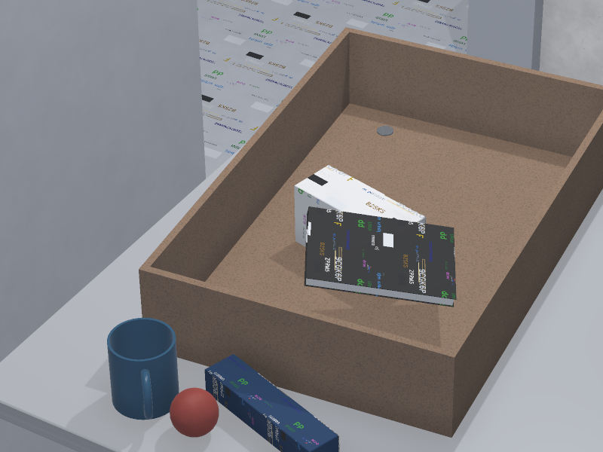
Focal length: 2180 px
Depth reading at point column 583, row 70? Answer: About 4.23 m.
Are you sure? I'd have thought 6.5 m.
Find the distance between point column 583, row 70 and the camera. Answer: About 4.23 m.
